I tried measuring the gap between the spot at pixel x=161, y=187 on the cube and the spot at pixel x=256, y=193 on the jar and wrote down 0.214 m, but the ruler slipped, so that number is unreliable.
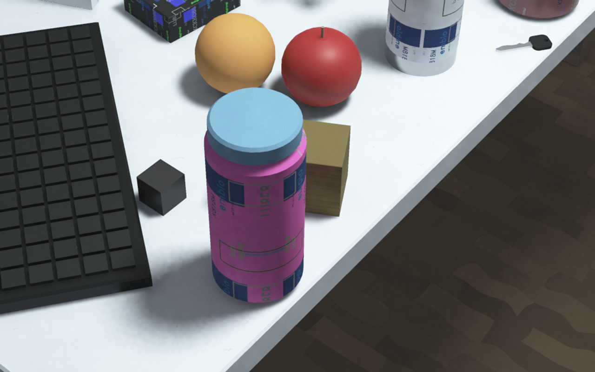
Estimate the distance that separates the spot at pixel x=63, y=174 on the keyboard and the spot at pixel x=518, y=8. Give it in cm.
43.7

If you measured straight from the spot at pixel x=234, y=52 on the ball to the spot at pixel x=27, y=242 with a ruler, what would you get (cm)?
22.5

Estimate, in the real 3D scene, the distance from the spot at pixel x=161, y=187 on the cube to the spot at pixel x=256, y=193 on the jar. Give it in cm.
14.8

